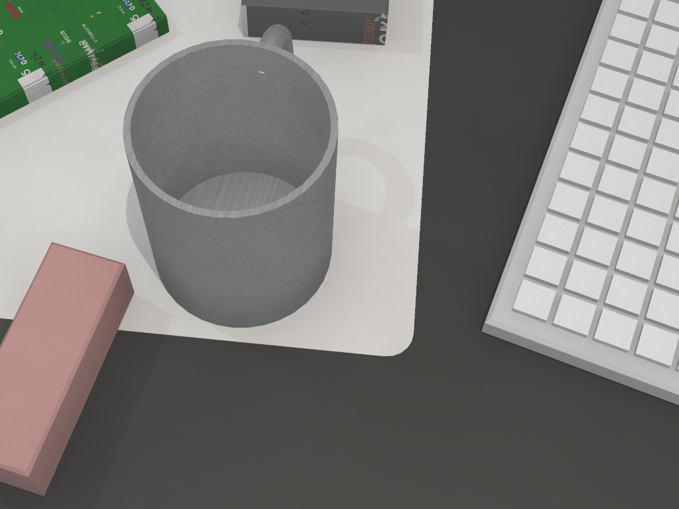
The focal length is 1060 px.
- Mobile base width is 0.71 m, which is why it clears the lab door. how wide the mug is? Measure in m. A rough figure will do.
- 0.08 m
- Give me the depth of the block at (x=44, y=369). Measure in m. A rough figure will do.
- 0.45 m
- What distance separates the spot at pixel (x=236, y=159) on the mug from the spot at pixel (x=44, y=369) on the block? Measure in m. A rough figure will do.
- 0.14 m
